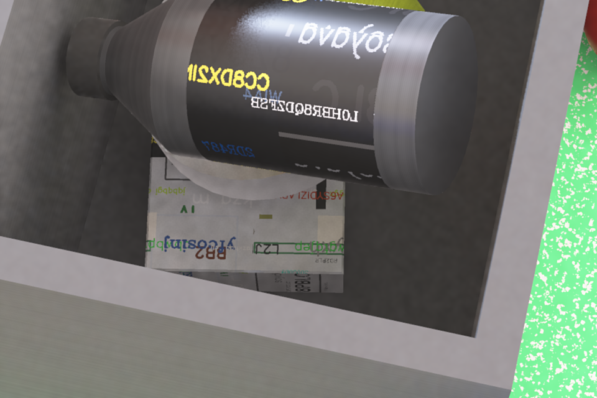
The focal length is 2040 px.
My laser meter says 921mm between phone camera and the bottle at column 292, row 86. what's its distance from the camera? 921mm.
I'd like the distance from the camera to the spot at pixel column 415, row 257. Around 1151mm.
